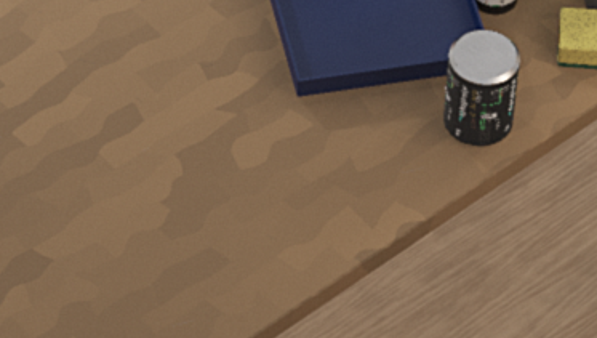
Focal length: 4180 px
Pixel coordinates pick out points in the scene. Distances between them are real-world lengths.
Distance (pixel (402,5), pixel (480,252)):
0.76 m
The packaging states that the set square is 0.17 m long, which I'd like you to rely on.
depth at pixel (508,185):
5.29 m
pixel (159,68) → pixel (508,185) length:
0.94 m
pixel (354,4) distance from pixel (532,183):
0.83 m
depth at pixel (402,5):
4.52 m
